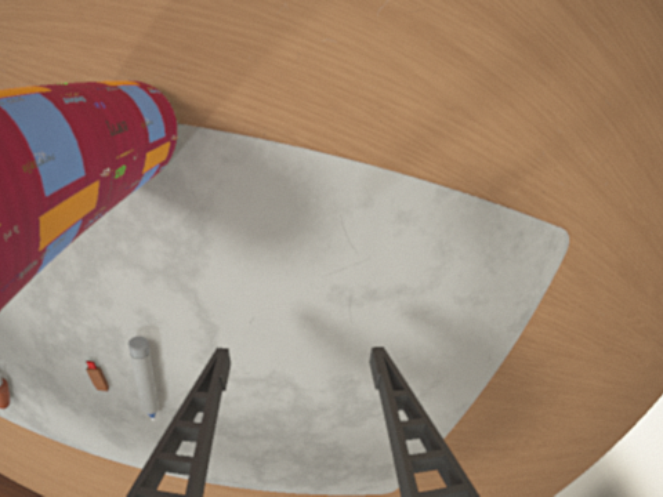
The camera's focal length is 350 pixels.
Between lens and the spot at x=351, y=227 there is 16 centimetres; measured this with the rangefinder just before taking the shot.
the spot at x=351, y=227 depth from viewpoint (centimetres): 16
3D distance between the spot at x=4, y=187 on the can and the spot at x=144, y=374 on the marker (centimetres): 17
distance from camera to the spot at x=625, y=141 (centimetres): 16
